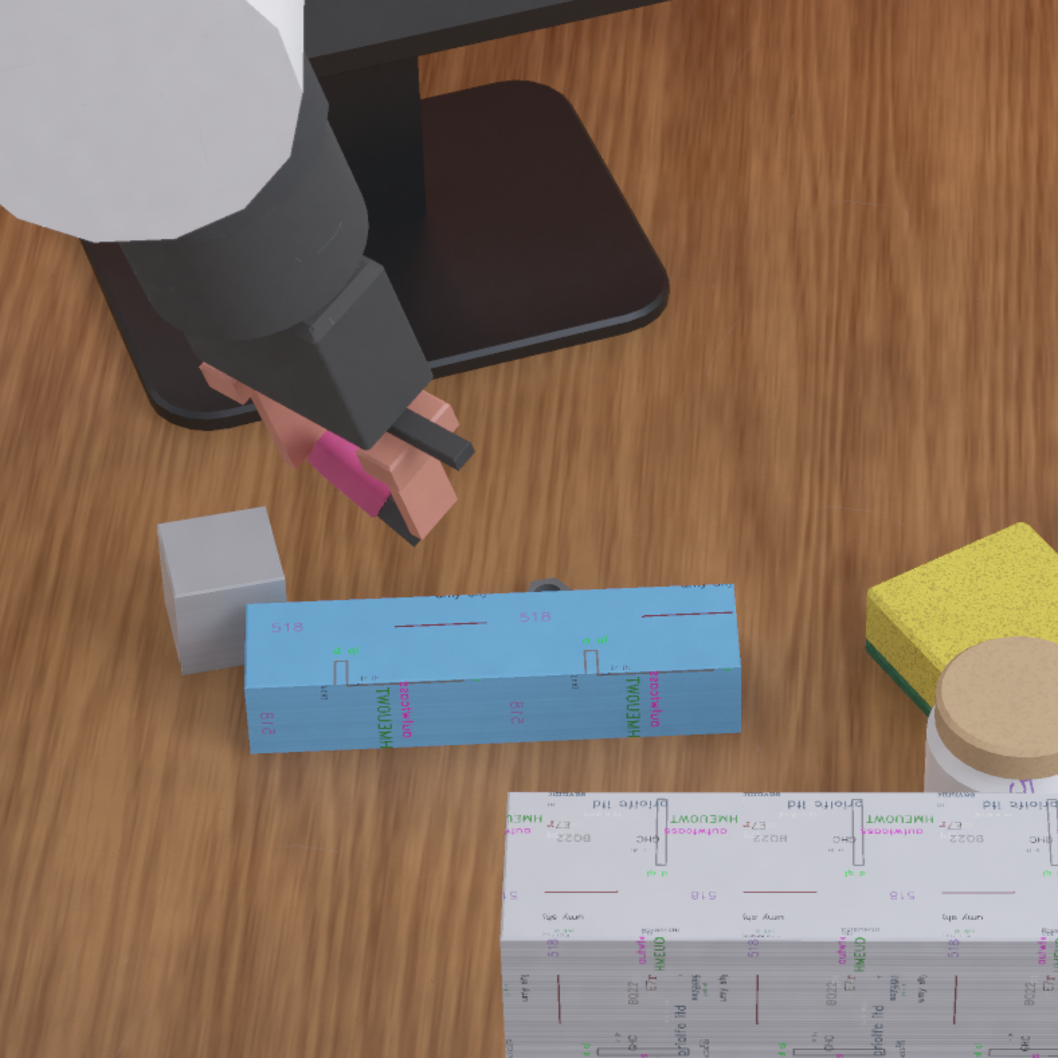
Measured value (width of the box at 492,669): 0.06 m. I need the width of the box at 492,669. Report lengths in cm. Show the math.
Actual size ≈ 6.0 cm (as stated)
There's nothing to calculate: the width is 6.0 cm.
